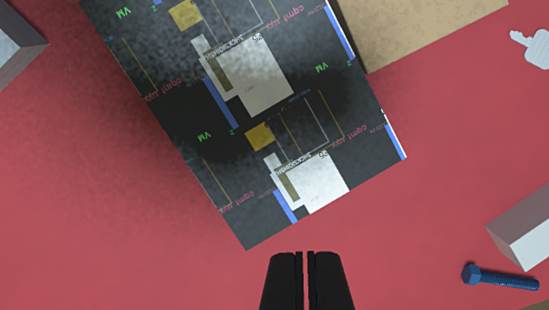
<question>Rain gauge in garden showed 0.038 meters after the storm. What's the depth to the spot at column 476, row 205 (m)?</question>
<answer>Roughly 0.392 metres from the viewpoint.</answer>
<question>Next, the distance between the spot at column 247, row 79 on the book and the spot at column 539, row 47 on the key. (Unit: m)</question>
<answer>Approximately 0.22 metres.</answer>
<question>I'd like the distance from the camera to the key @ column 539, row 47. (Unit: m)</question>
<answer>About 0.361 metres.</answer>
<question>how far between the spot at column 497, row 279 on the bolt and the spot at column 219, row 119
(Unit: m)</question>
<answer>Straight line: 0.263 metres.</answer>
